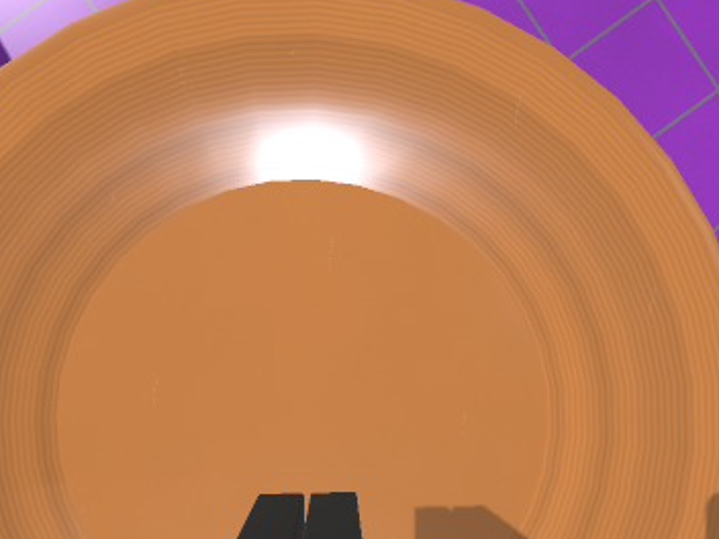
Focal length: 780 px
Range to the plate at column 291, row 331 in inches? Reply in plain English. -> The plate at column 291, row 331 has a depth from the camera of 7.3 inches.
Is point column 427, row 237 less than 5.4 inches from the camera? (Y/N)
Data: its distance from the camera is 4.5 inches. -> Y.
